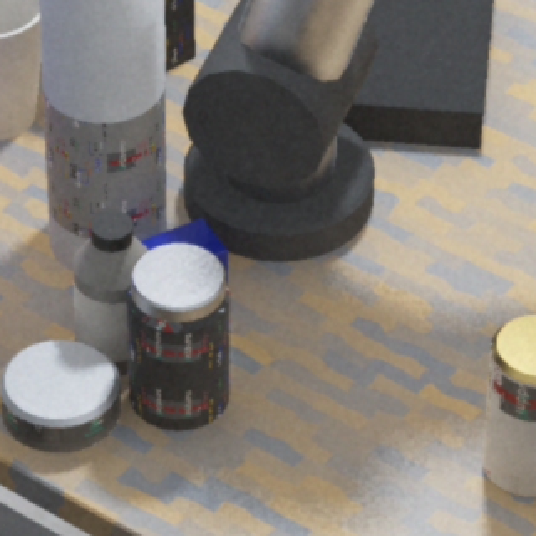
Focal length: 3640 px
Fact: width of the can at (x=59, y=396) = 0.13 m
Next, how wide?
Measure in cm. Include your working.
Actual size ≈ 13.0 cm, as given
There's nothing to calculate: the width is 13.0 cm.
